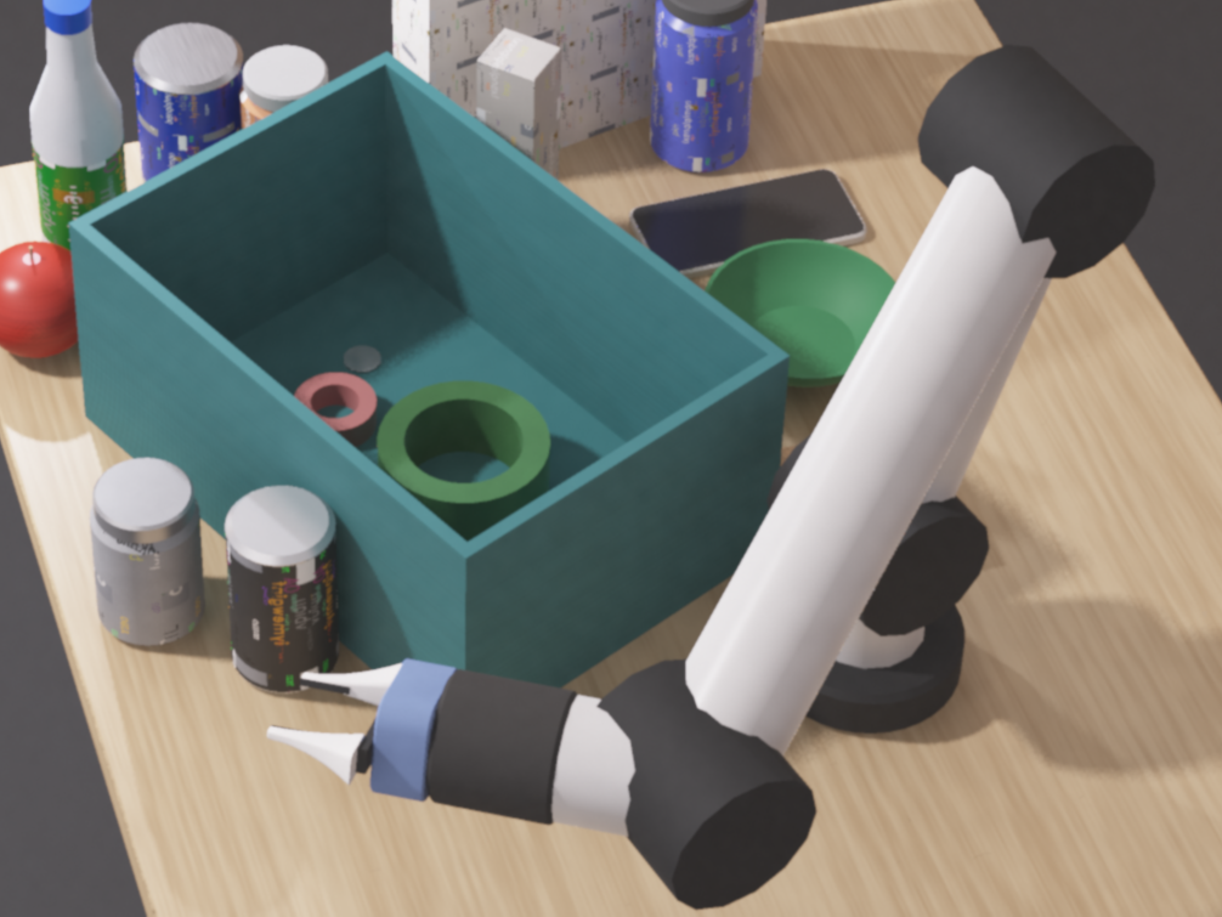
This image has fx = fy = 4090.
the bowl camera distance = 2.8 metres
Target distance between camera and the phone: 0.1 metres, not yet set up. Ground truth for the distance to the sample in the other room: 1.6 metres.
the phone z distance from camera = 2.8 metres
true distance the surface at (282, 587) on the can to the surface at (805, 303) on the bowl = 0.5 metres
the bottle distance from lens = 2.7 metres
